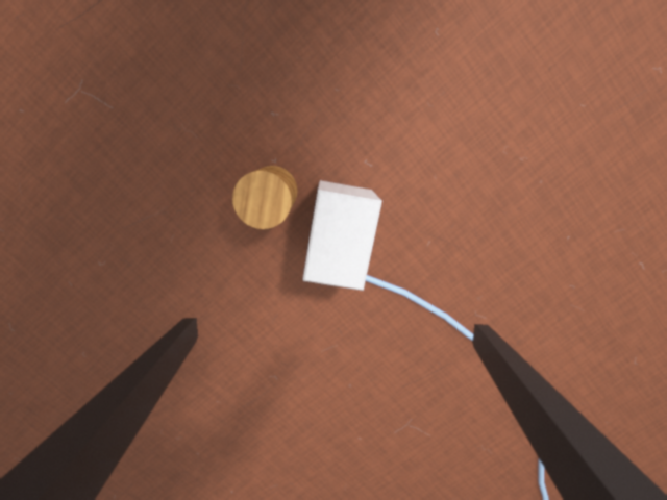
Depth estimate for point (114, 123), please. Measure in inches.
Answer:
9.7
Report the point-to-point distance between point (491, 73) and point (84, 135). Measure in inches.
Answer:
10.1
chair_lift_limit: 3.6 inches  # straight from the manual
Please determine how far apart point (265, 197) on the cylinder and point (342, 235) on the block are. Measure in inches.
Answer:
1.8
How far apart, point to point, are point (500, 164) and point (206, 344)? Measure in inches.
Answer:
9.4
